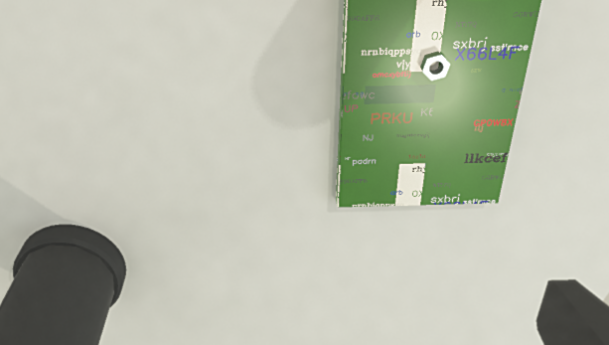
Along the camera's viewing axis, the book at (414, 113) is 16.8 inches out.
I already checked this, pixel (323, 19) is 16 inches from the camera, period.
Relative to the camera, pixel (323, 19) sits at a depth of 16 inches.
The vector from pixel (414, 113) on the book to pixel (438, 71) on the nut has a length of 1.5 inches.
